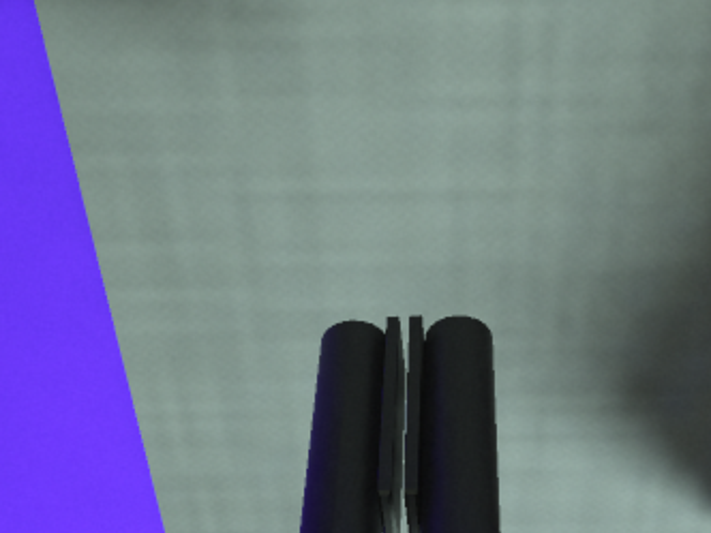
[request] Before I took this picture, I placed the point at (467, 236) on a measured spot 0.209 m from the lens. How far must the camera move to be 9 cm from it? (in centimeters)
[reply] 11.9
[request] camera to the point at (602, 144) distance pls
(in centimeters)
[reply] 19.4
